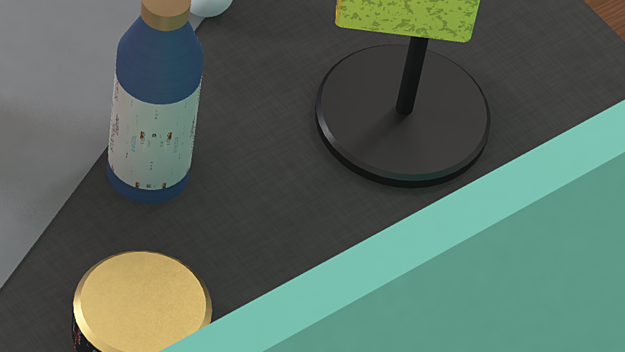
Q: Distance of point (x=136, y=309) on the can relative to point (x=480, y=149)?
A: 0.3 metres.
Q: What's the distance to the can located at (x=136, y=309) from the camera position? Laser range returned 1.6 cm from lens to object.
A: 1.6 cm can't be right. It looks like about 1.6 metres.
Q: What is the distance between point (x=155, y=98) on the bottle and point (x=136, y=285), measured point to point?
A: 0.1 metres.
